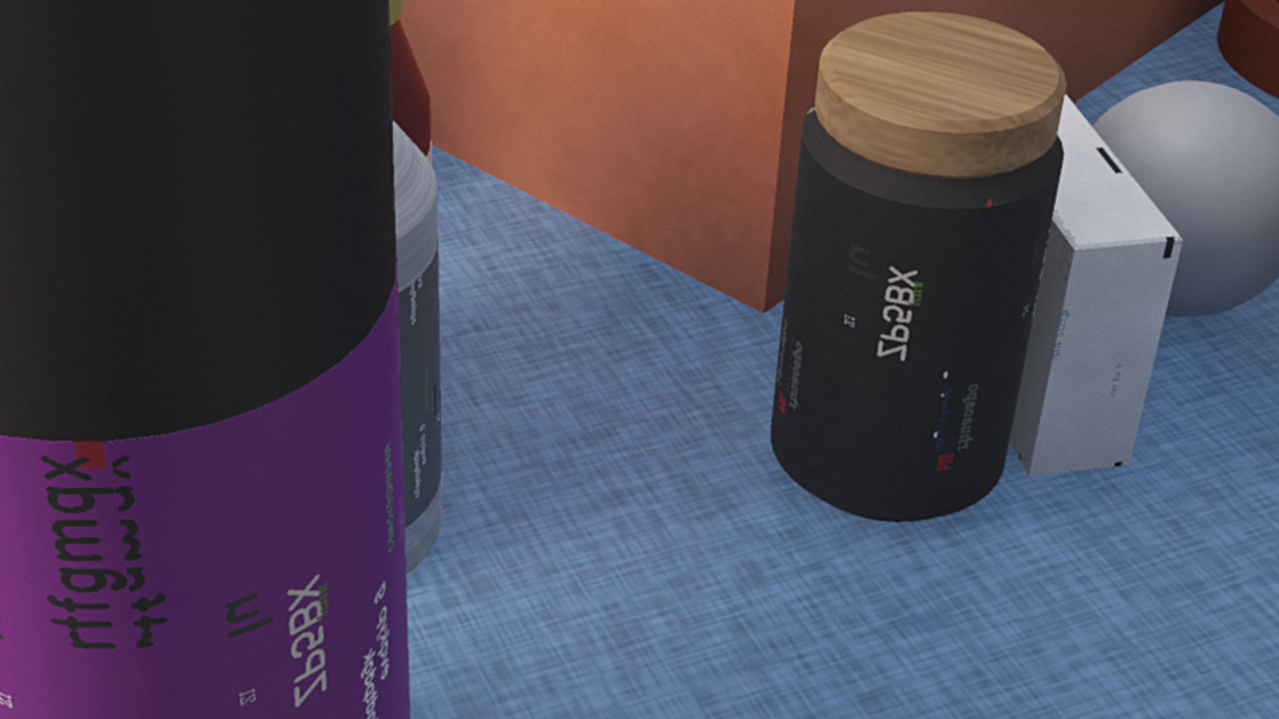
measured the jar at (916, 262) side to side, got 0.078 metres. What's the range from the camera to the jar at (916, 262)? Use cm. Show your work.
Real span = 7.8 cm (your figure)
Endpoints: (789, 253), (1039, 280)
Span in pixels = √((1039 − 789)² + (280 − 253)²) = 251 px
Focal length ≈ 2030 px
Distance = focal length × real span / span in pixels = 2030 × 7.8 / 251 = 63.1 cm
